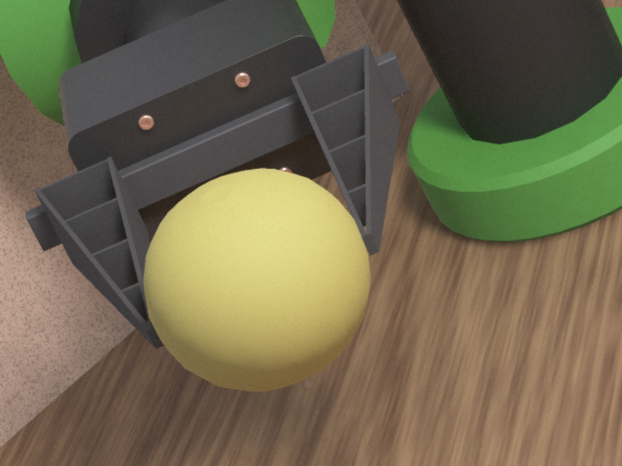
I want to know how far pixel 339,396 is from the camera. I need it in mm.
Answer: 809 millimetres.
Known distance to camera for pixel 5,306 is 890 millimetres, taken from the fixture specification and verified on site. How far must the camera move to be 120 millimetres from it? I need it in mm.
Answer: 770 millimetres.
